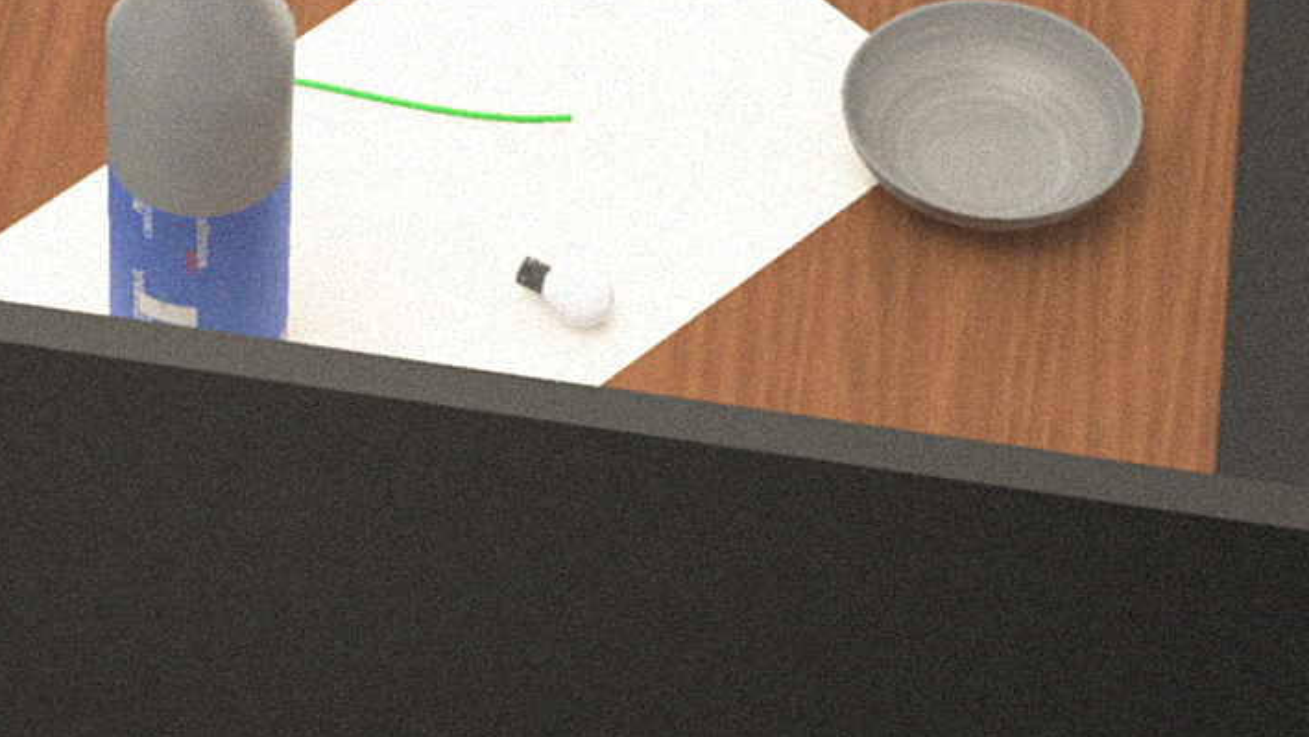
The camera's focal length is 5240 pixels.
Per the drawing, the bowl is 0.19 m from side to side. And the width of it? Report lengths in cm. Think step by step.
Actual span ≈ 19.0 cm (from the question)
There's nothing to calculate: the width is 19.0 cm.
